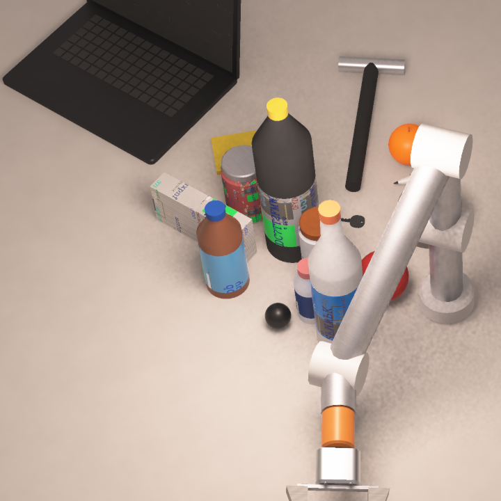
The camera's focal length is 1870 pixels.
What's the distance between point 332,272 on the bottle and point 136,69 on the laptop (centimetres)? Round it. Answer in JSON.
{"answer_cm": 71}
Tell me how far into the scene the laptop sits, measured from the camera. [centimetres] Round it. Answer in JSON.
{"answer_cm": 313}
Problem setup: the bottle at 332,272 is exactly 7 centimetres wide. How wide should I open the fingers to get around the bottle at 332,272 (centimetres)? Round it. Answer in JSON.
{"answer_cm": 7}
